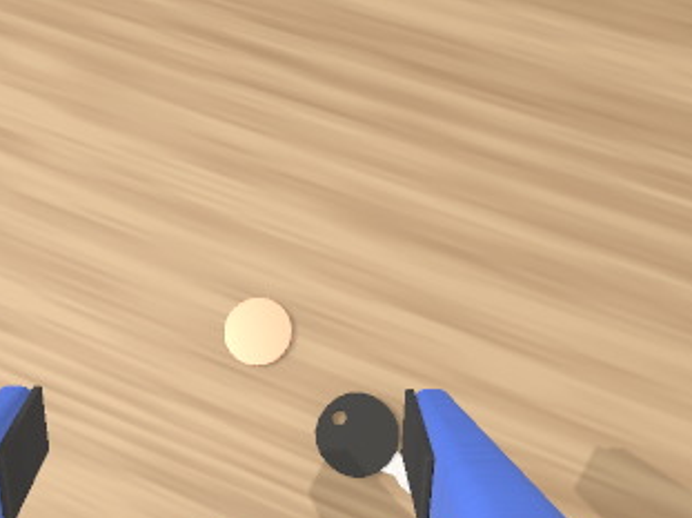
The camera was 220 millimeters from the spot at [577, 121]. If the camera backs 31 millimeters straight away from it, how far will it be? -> 251 millimeters
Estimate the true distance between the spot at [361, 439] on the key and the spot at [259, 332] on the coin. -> About 39 millimeters
